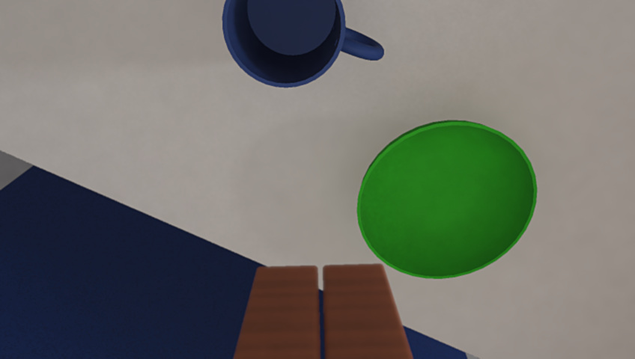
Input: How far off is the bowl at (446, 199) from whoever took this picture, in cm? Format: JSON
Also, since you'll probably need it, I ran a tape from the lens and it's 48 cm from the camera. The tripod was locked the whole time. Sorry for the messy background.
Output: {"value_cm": 48}
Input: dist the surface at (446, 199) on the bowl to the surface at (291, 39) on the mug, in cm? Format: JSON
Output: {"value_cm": 22.2}
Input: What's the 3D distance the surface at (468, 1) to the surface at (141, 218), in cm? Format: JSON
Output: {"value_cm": 83.9}
